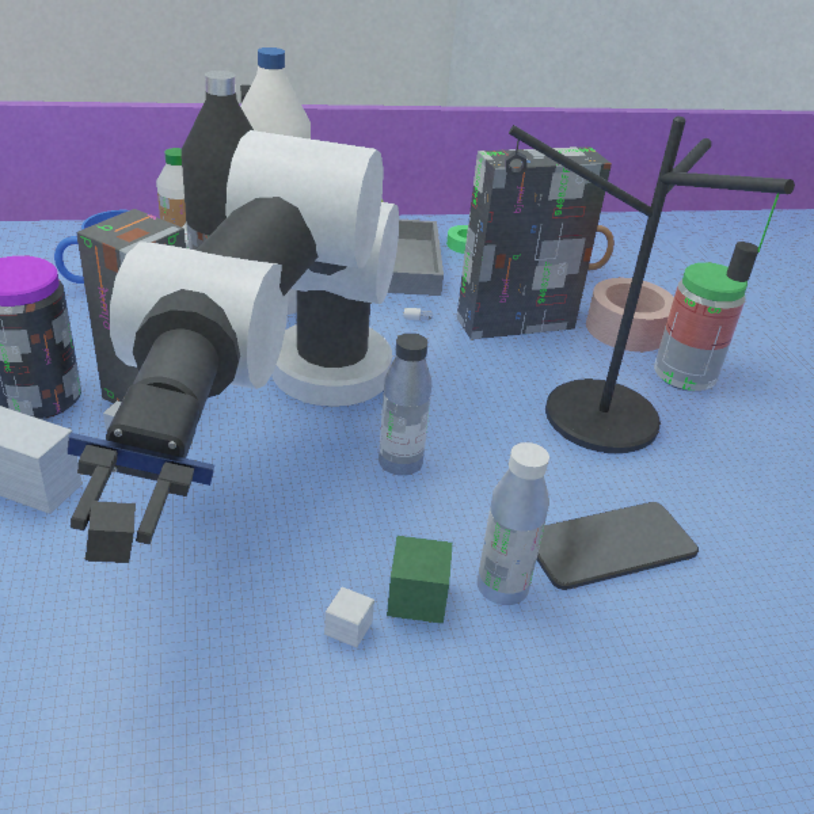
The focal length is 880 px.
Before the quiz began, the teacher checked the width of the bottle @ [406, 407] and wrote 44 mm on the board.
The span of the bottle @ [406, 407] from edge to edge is 44 mm.
